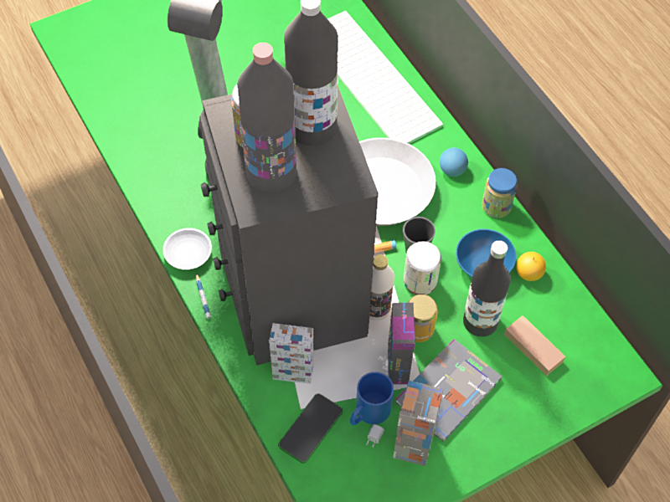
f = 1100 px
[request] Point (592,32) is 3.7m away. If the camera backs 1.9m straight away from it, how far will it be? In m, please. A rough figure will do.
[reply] 5.6
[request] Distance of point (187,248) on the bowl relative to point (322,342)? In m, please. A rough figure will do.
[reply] 0.4
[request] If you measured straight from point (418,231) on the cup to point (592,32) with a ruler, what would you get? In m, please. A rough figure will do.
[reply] 1.6
